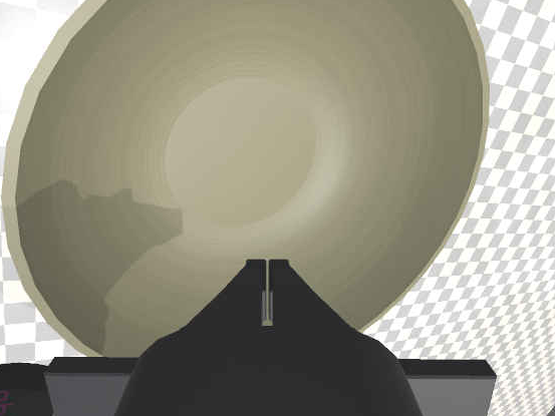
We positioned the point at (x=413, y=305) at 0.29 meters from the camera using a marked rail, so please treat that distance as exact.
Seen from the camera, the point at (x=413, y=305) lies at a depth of 0.29 meters.
